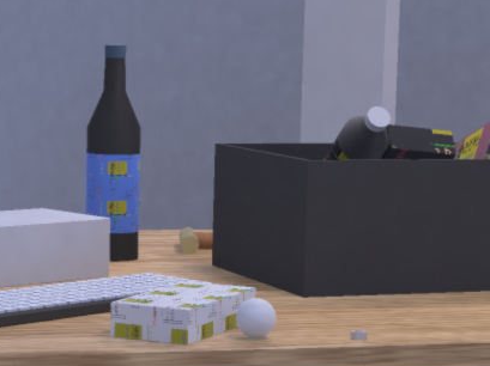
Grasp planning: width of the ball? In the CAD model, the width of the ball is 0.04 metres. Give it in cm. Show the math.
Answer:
Real size = 4.0 cm, as given
So the width is 4.0 cm.
